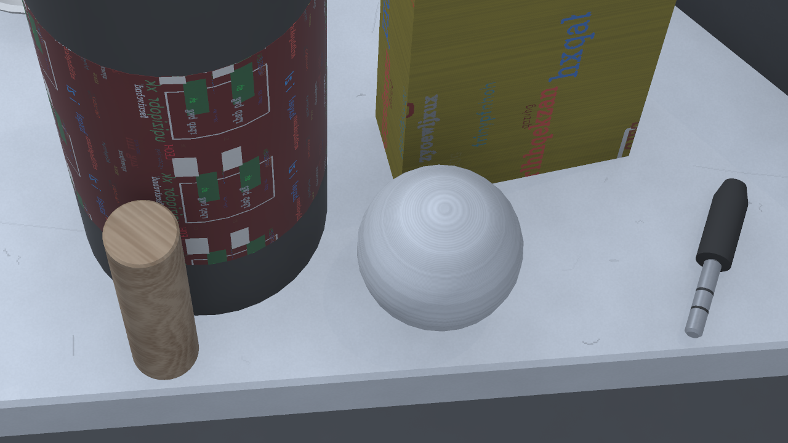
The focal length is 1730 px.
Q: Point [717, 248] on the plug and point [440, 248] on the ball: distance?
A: about 11.1 cm
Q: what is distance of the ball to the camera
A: about 56 cm
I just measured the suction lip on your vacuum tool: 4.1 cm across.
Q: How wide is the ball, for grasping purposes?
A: about 5.5 cm
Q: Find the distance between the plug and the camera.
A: about 60.9 cm
